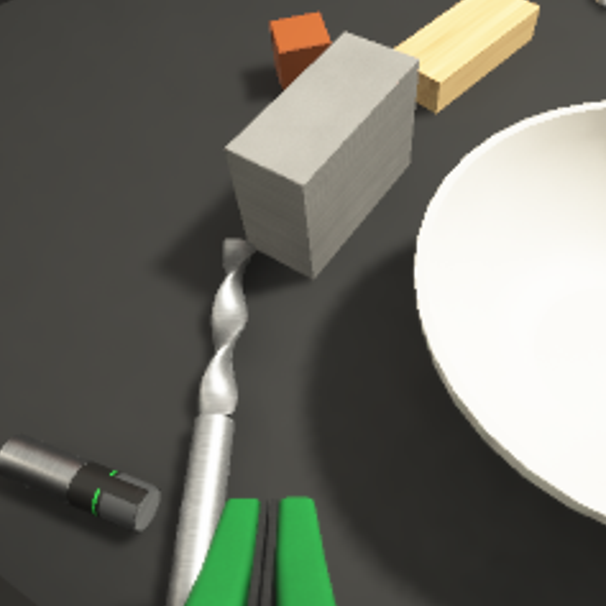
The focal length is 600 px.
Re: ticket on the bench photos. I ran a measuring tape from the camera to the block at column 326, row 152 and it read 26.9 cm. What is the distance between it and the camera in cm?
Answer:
26.9 cm
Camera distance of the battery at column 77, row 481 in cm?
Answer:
24.5 cm
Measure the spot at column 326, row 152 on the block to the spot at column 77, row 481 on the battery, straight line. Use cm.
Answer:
17.6 cm
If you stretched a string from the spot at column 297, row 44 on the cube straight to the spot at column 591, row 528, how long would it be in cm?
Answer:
30.8 cm
